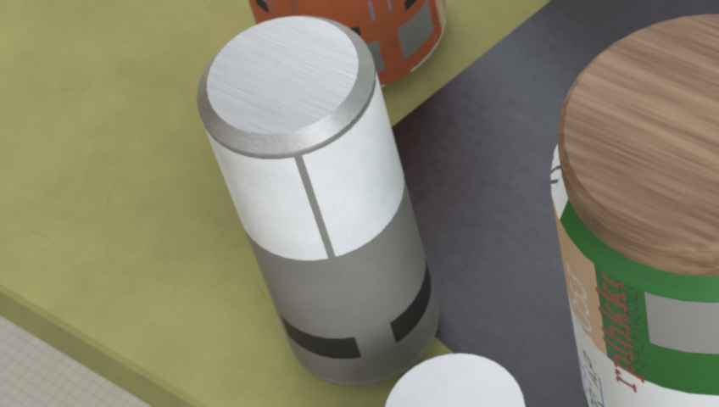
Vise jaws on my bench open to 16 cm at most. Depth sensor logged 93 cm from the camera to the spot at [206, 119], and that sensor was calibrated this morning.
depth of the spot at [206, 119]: 93 cm
